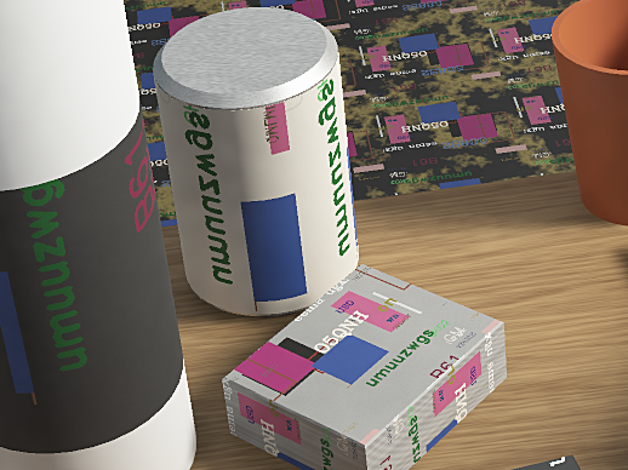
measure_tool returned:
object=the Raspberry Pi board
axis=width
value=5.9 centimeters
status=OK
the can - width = 7.2 centimeters.
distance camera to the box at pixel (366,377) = 74.8 centimeters.
